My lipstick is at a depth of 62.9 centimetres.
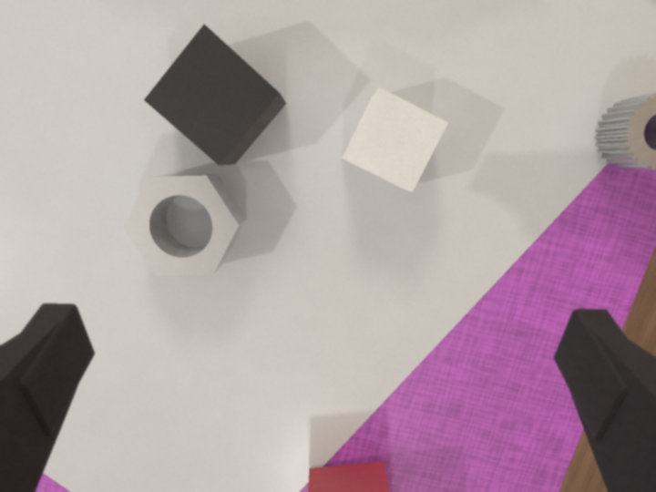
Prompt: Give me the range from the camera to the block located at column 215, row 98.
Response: 16.1 centimetres

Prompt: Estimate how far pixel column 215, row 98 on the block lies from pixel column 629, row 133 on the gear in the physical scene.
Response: 15.3 centimetres

